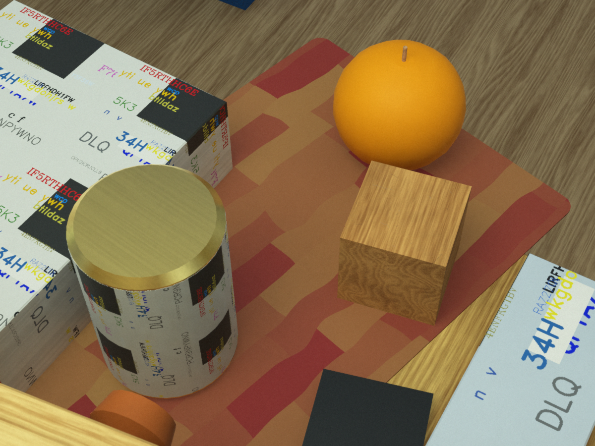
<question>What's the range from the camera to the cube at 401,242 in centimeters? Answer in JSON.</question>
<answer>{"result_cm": 50.4}</answer>
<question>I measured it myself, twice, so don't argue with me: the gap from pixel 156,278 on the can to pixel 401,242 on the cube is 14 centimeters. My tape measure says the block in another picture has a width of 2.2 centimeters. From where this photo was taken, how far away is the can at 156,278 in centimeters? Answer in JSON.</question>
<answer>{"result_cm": 42.8}</answer>
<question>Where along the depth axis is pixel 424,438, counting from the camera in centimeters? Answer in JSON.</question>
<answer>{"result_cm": 48.9}</answer>
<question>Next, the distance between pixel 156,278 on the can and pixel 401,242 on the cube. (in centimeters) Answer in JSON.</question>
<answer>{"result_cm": 14}</answer>
